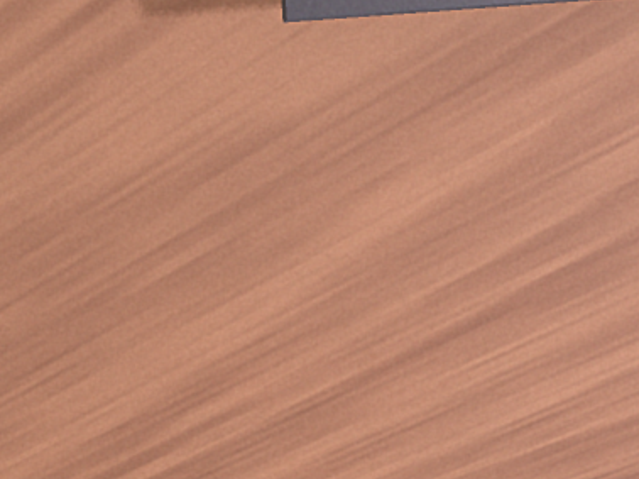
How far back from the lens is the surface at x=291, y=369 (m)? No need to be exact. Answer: 0.23 m
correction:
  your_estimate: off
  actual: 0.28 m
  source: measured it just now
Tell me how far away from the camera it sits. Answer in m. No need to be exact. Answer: 0.28 m
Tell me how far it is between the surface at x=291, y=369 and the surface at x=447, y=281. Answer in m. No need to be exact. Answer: 0.06 m
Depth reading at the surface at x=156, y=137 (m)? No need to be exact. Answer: 0.23 m
